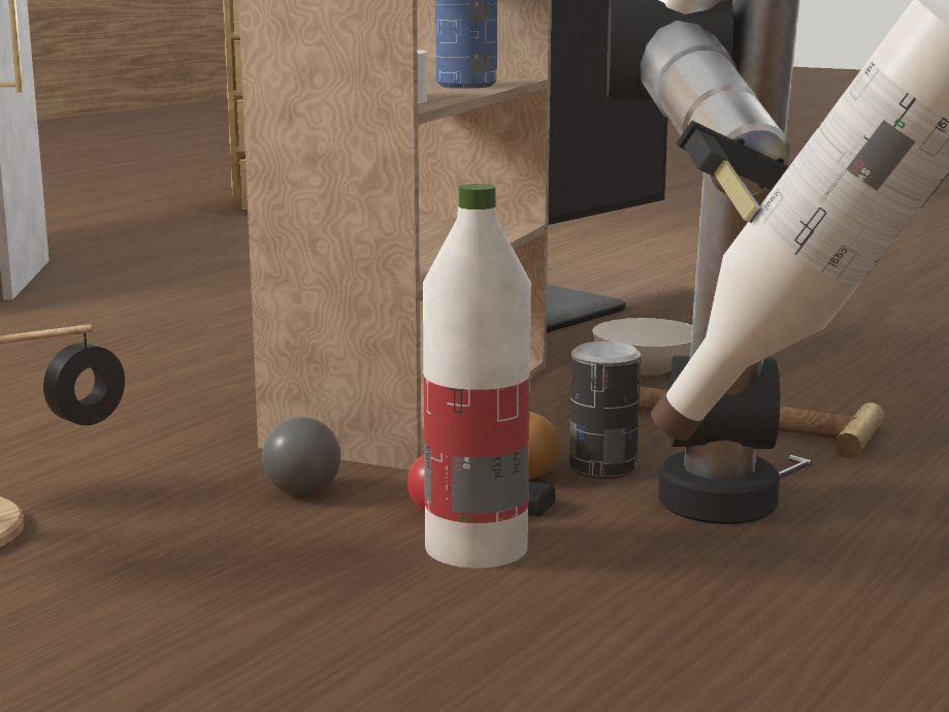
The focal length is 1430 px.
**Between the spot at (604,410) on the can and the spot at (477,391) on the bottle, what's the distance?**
around 25 cm

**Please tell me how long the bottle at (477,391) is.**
around 31.5 cm

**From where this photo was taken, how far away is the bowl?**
around 177.5 cm

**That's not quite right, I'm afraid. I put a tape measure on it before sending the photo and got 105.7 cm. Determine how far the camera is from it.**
105.7 cm

